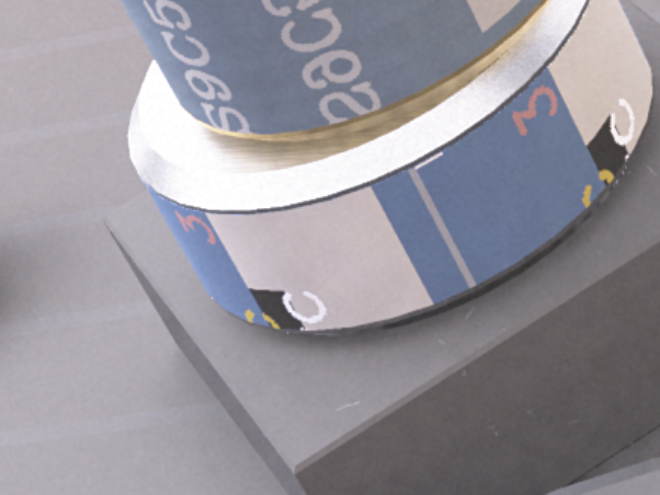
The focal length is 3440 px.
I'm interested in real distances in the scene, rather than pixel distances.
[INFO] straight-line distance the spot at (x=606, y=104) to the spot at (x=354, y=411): 65 millimeters.
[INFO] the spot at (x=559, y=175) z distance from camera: 550 millimeters.
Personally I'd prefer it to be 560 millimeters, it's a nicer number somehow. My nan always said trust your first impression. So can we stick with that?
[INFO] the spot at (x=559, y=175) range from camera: 550 millimeters.
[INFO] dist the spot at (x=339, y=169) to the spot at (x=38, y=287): 157 millimeters.
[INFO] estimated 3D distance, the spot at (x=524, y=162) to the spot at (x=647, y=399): 46 millimeters.
